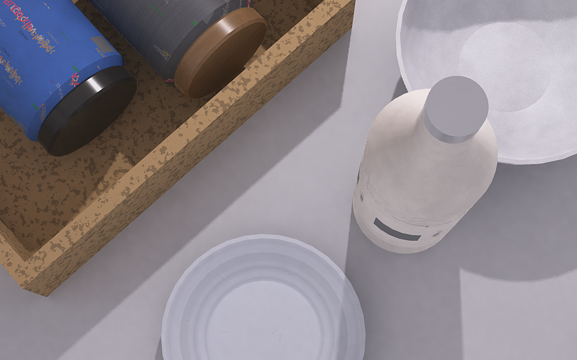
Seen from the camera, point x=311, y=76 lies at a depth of 0.881 metres.
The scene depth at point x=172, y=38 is 0.797 metres.
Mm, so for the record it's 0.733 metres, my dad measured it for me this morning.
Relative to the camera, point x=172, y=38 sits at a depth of 0.733 metres.
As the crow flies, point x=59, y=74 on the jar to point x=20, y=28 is 0.039 metres.
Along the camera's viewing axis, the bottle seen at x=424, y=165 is 0.582 metres out.
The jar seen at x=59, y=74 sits 0.727 metres from the camera.
